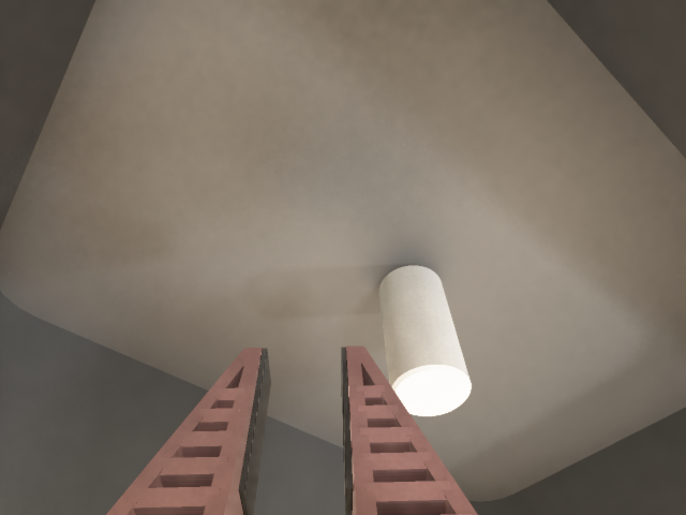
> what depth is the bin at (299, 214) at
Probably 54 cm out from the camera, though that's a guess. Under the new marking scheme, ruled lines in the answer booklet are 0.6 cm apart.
Approx. 13.3 cm.
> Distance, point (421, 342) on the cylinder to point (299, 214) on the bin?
Approx. 5 cm.
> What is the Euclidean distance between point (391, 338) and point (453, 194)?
Approx. 4.4 cm.
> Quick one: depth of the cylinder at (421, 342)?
Approx. 11.8 cm.
